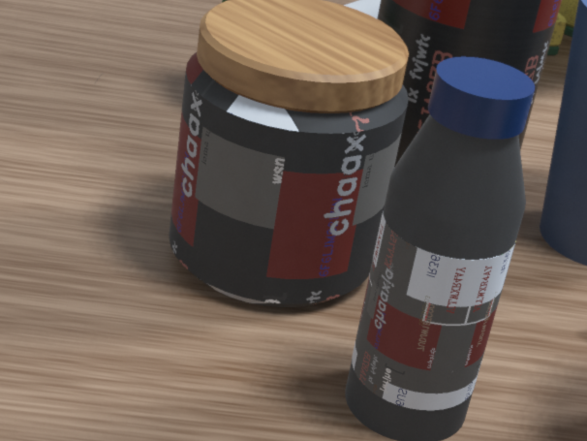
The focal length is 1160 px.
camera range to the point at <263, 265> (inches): 17.1
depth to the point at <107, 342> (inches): 16.4
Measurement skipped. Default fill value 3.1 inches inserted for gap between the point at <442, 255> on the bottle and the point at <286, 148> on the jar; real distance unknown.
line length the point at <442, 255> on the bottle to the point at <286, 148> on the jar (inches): 3.2
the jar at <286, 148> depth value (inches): 16.1
